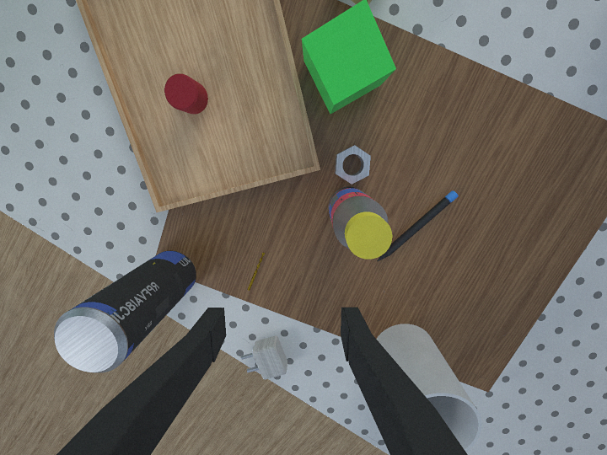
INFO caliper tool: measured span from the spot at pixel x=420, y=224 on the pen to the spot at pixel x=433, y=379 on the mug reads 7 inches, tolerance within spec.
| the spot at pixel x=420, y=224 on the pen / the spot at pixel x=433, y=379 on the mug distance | 7 inches |
